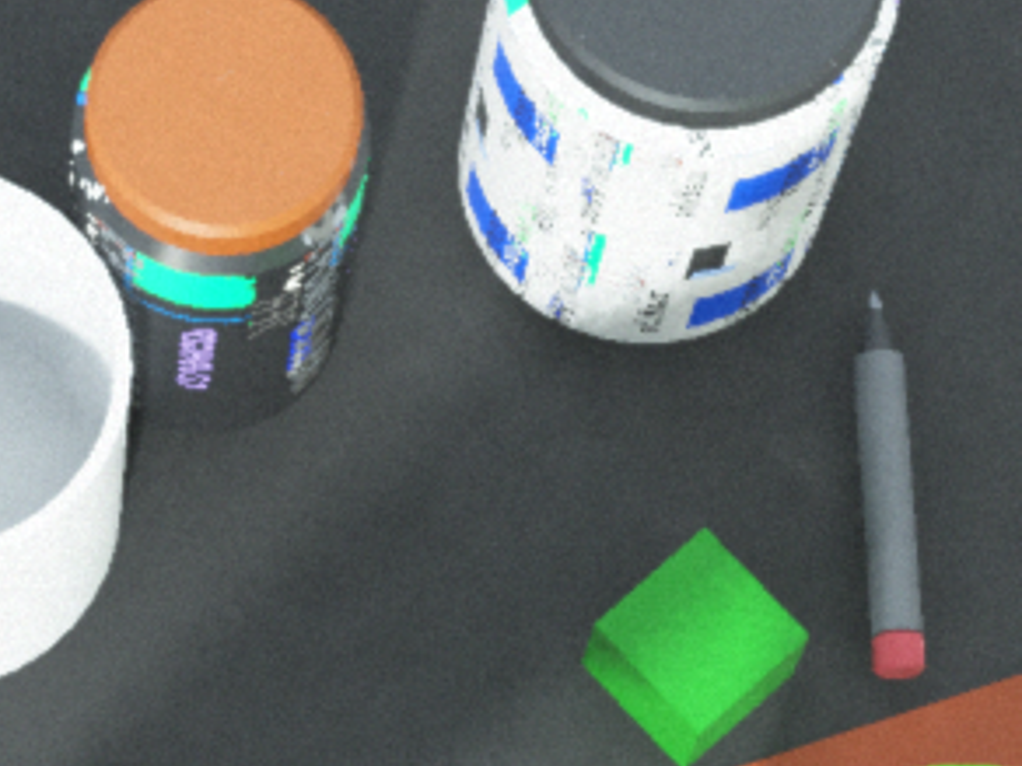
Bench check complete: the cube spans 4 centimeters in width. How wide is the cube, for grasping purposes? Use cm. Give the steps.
True span ≈ 4.0 cm (from the question)
No estimate is needed, so the answer is 4.0 cm.
